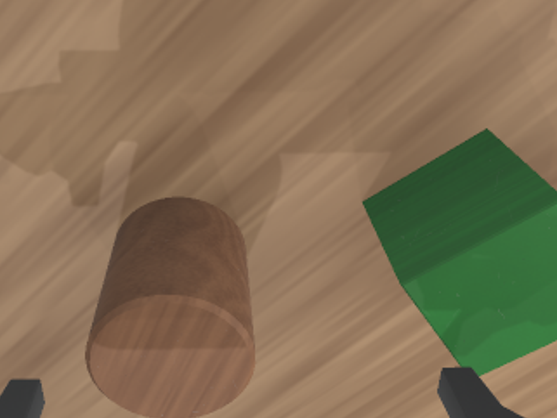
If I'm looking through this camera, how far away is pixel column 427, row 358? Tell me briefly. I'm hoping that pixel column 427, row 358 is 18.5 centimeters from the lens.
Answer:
I'd estimate 23.1 centimeters.
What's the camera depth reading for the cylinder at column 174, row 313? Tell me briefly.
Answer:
It's 14 centimeters away.
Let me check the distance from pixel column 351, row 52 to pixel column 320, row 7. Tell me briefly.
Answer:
Somewhere around 1.6 centimeters.
